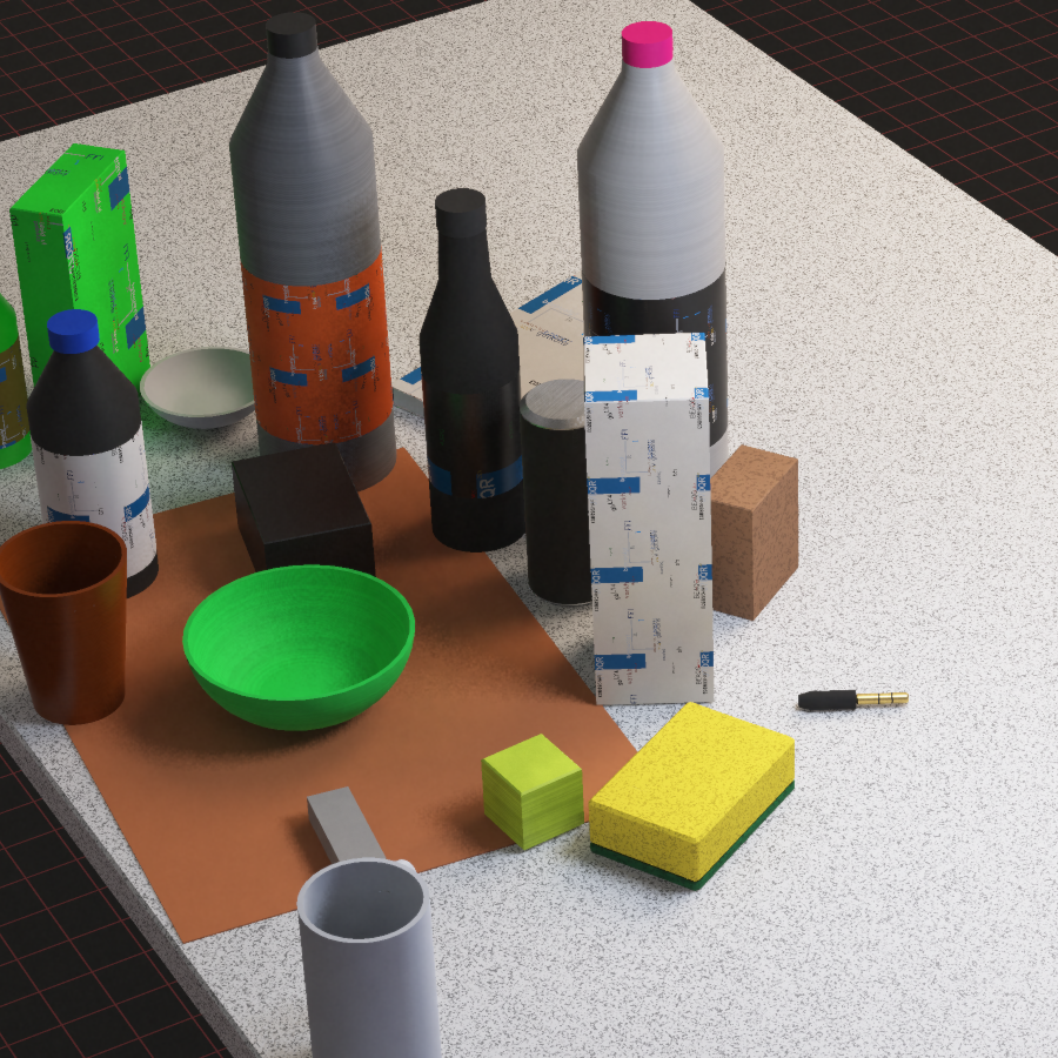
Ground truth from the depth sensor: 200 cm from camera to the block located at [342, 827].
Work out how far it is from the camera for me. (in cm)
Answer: 200 cm.
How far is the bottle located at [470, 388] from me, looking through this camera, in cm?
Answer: ~217 cm.
